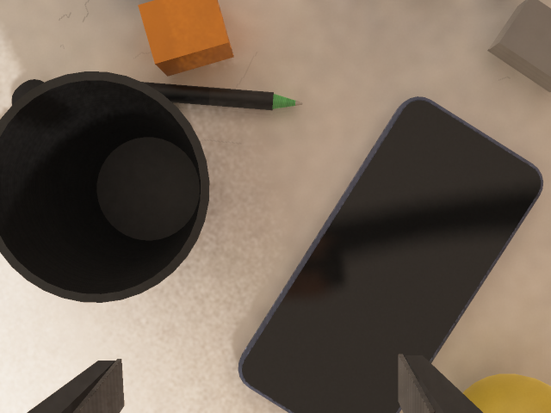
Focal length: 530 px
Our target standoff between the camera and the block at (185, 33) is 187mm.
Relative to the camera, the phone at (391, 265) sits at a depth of 247mm.
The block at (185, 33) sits 229mm from the camera.
